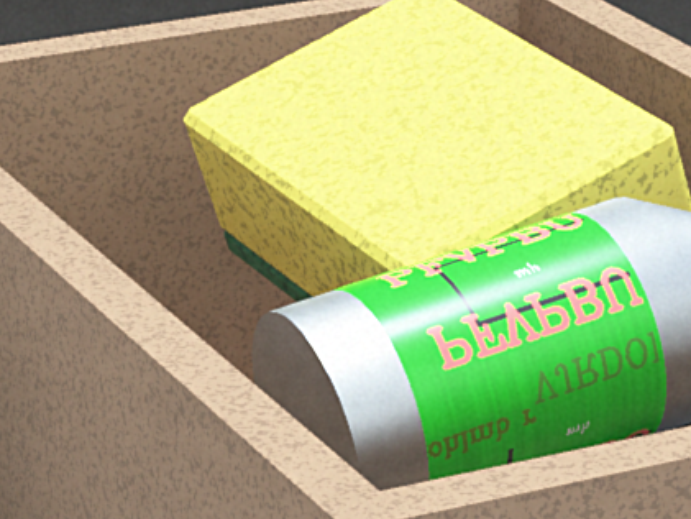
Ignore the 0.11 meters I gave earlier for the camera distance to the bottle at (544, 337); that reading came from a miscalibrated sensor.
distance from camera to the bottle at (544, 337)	0.719 meters
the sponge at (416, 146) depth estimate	0.806 meters
